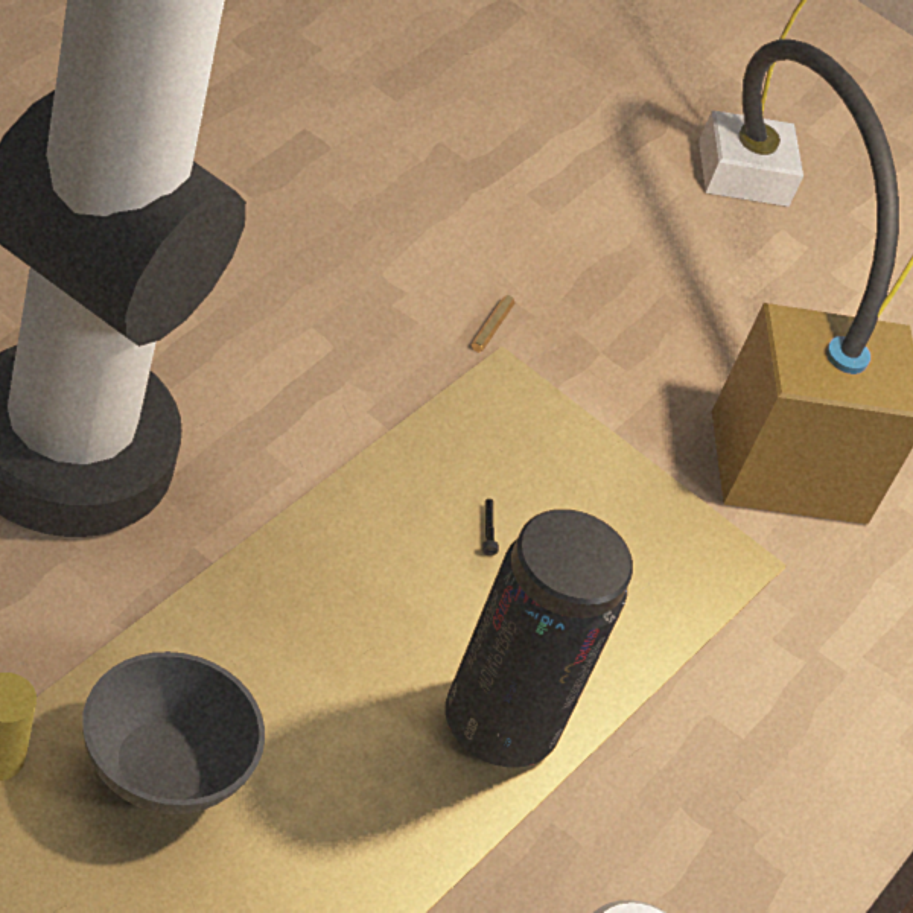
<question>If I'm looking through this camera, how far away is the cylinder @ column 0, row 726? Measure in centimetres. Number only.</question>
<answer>116.1</answer>
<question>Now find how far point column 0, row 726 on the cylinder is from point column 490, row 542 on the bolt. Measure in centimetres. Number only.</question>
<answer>31.8</answer>
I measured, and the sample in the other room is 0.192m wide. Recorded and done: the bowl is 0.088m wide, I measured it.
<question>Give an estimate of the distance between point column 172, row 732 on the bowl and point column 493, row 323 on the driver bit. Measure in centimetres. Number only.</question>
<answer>36.9</answer>
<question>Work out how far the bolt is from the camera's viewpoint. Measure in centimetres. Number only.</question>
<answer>135.9</answer>
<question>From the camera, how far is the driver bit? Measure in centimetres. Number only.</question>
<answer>147.9</answer>
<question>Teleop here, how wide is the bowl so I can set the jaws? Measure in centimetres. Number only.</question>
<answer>8.8</answer>
